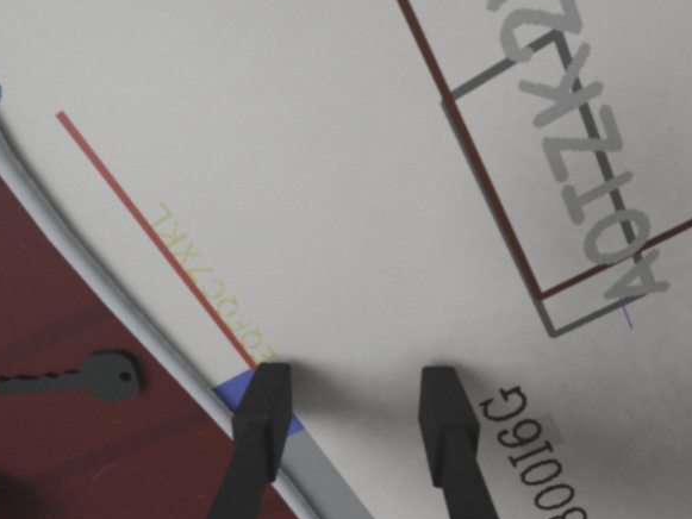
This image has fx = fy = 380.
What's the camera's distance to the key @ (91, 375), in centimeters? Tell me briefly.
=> Approximately 12.7 centimeters.
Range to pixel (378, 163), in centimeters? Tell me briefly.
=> Close to 10.7 centimeters.
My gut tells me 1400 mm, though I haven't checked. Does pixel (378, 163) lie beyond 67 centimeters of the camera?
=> No
